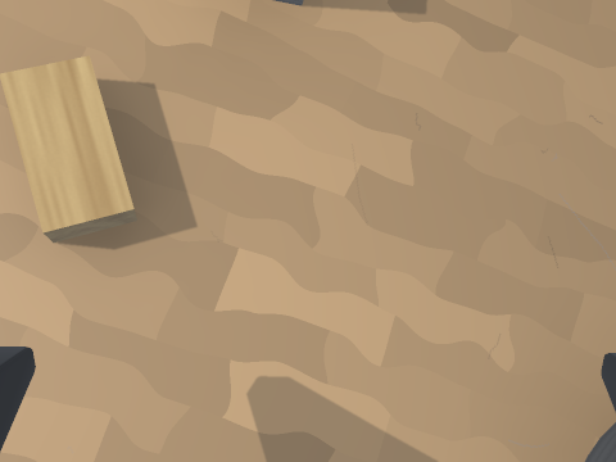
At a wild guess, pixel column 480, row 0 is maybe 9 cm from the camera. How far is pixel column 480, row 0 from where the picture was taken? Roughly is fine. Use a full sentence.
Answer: The depth at pixel column 480, row 0 is 21 cm.
